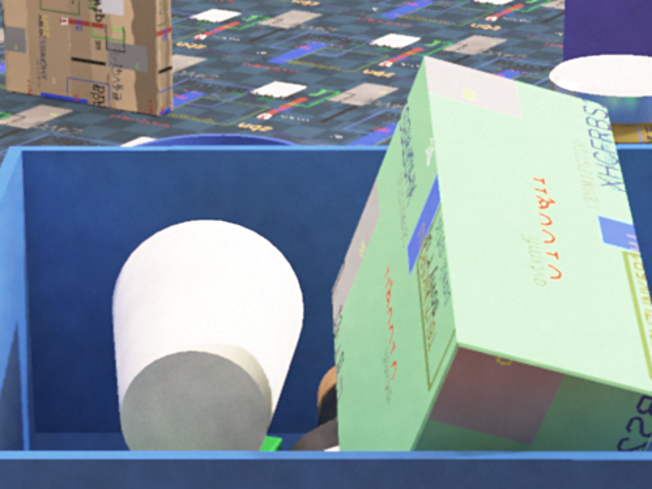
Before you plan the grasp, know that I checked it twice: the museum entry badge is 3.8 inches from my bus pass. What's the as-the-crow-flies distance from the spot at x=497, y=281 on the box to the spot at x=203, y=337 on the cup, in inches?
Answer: roughly 6.8 inches
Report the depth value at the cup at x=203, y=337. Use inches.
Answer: roughly 33.4 inches
